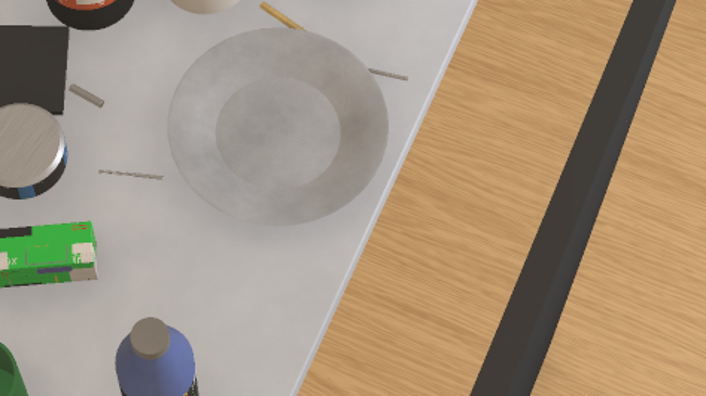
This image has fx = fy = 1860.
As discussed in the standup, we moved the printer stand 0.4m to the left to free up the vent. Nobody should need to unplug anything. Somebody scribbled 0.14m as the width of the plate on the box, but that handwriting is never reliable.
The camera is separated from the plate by 1.72m.
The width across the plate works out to 0.2m.
